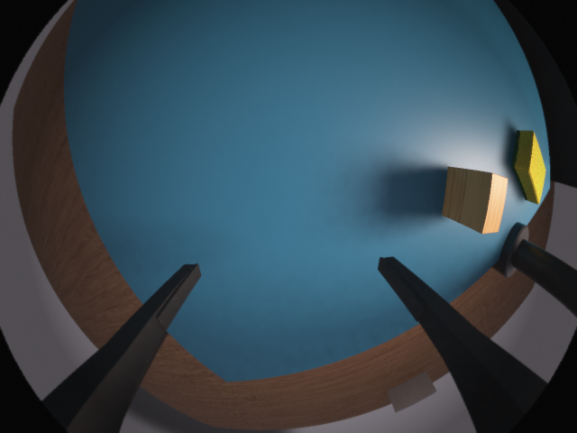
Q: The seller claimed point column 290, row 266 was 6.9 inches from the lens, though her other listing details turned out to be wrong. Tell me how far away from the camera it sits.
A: About 5.7 inches.
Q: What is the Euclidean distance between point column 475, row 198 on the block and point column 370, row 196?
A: About 3.5 inches.
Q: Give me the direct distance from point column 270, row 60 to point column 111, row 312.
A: About 97.4 inches.
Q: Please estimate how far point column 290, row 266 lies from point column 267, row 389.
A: About 92.8 inches.
